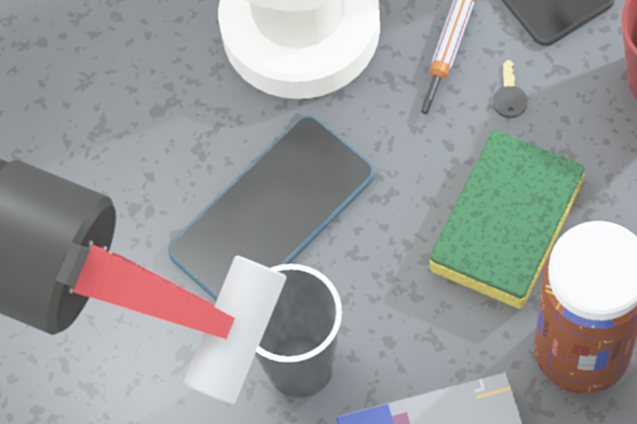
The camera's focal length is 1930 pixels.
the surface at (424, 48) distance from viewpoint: 1406 mm
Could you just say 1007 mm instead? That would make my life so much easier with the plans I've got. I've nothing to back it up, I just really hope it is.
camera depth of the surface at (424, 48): 1406 mm
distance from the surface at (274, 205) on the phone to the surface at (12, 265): 397 mm
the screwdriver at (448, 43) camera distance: 1391 mm
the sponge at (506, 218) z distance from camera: 1321 mm
